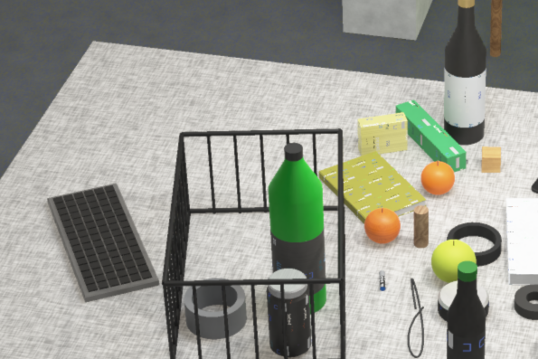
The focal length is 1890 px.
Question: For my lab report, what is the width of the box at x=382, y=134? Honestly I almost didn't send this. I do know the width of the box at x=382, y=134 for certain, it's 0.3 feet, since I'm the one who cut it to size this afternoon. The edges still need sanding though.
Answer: 0.3 feet

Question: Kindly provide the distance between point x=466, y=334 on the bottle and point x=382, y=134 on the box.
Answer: 2.2 feet

